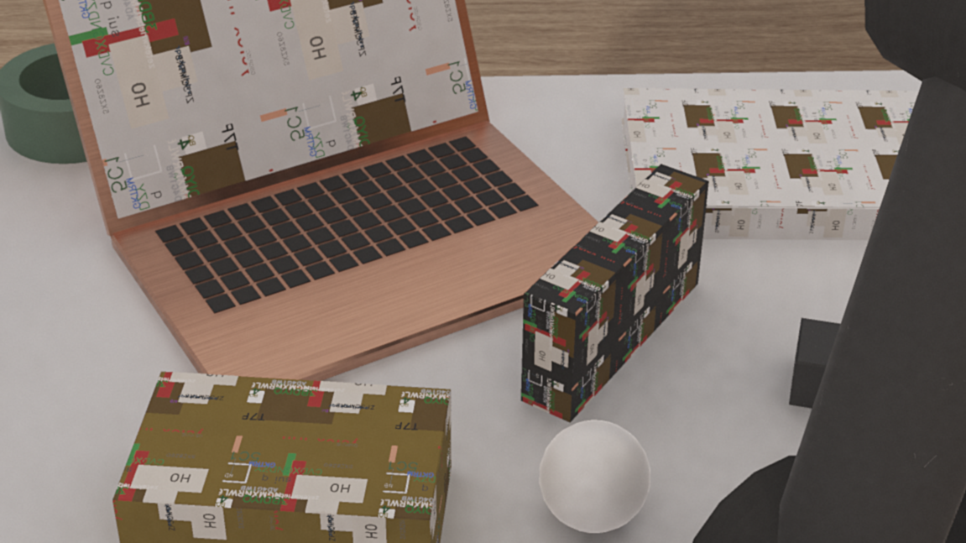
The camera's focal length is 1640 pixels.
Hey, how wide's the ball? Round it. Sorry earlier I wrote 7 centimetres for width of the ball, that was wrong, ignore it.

6 centimetres

